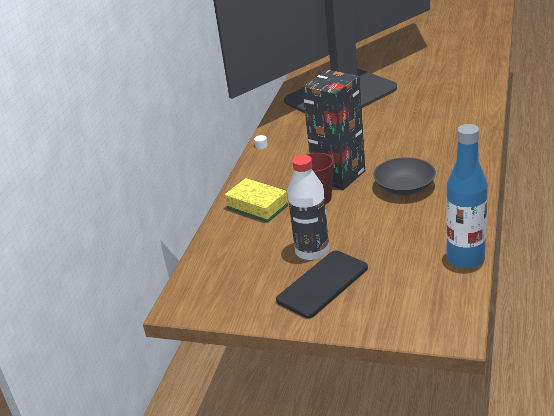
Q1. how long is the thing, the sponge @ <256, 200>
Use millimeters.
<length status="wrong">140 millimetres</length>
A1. 107 millimetres

